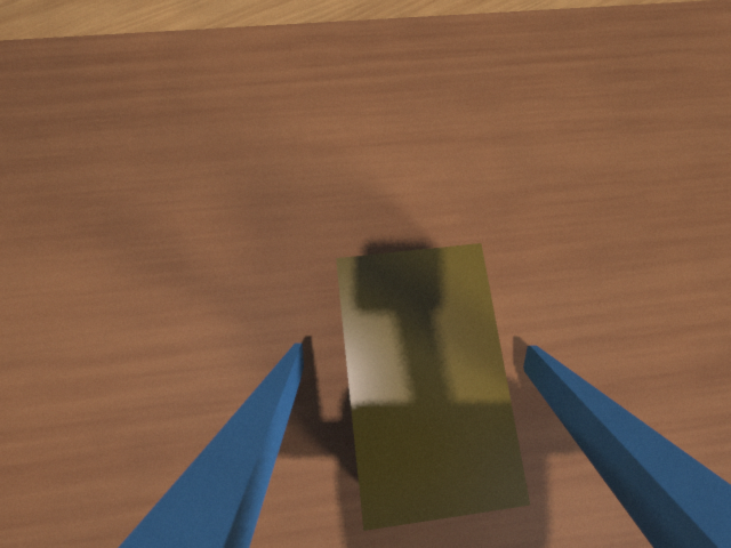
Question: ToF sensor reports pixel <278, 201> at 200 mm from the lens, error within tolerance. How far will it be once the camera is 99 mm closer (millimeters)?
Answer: 101

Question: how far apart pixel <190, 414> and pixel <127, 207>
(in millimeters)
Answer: 132

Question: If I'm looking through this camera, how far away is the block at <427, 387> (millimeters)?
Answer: 145

